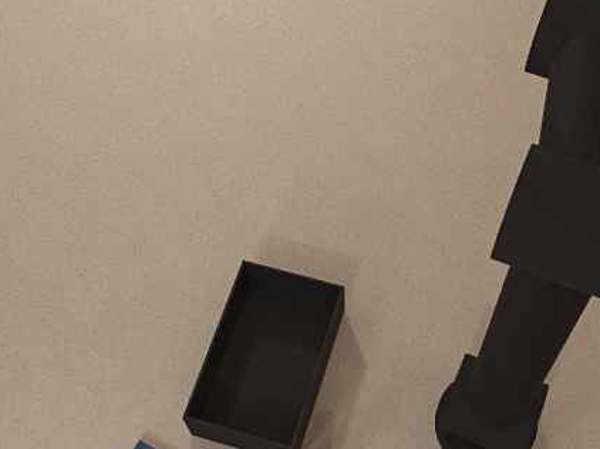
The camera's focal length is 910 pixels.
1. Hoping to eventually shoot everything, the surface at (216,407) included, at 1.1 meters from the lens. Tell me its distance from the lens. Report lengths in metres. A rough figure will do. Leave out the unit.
1.3
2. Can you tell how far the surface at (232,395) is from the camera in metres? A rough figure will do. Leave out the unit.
1.3
